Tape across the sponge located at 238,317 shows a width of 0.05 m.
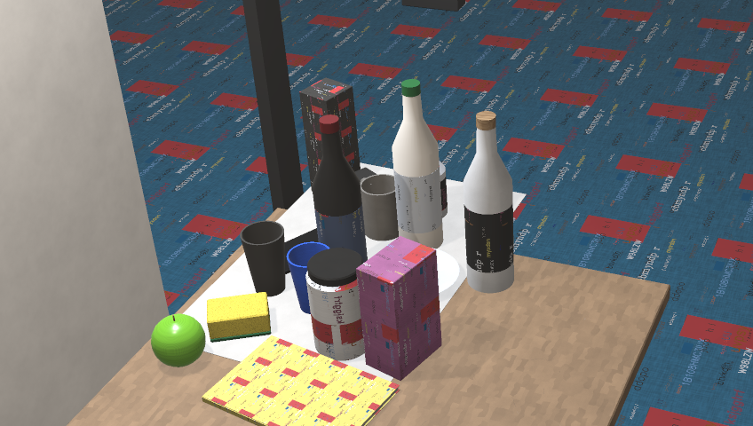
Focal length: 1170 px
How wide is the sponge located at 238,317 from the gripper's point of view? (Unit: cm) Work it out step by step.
Physical size: about 5.0 cm (given)
Answer: 5.0 cm
